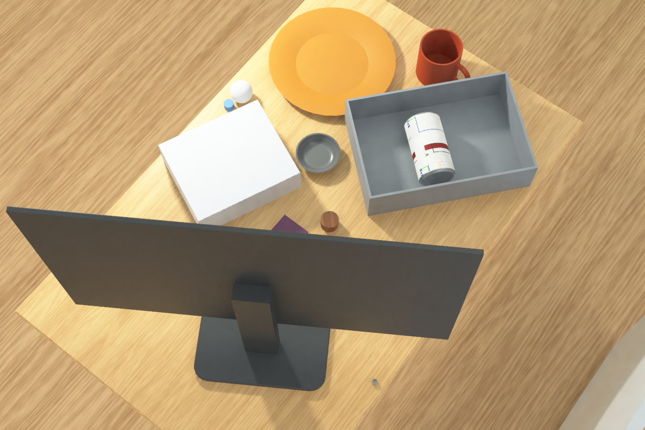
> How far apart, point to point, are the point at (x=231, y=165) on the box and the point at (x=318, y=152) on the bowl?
That's roughly 0.17 m.
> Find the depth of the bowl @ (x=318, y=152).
Approximately 1.76 m.
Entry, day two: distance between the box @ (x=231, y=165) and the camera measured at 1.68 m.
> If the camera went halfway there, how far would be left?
That would be 0.84 m.
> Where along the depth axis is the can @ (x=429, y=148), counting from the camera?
It's 1.68 m away.
